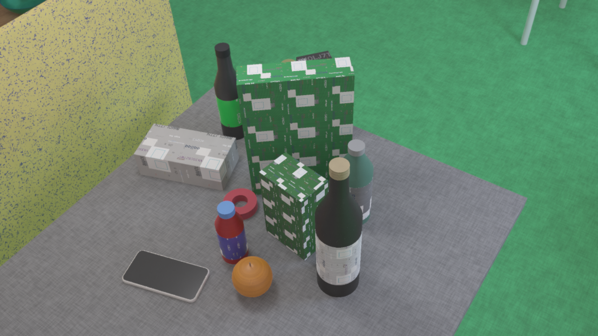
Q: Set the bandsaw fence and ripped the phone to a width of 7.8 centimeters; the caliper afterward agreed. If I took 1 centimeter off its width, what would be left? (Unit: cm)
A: 6.8 centimeters
